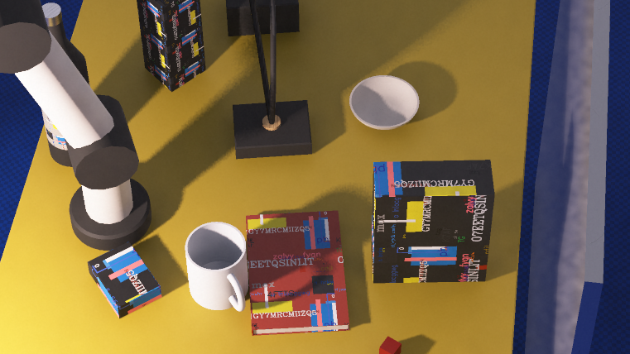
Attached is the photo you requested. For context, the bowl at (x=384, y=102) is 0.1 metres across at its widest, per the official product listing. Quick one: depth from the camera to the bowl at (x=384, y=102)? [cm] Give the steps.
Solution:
Physical size = 10.0 cm, as given
Opposite edges: (349, 102), (418, 102)
Size in the image = 418 - 349 = 69 px
Focal length: about 1700 px
Depth = focal length * physical size / size in the image = 1700 * 10.0 / 69 = 246.4 cm
